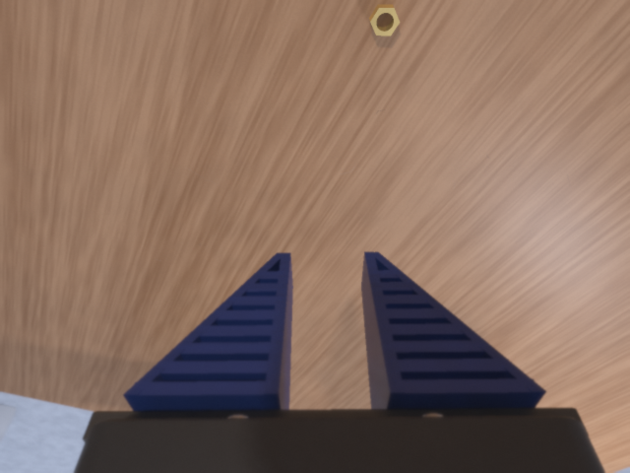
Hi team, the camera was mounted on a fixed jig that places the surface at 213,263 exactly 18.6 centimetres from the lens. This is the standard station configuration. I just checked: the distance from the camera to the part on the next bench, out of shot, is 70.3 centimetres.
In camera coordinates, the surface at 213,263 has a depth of 18.6 centimetres.
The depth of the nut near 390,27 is 11.7 centimetres.
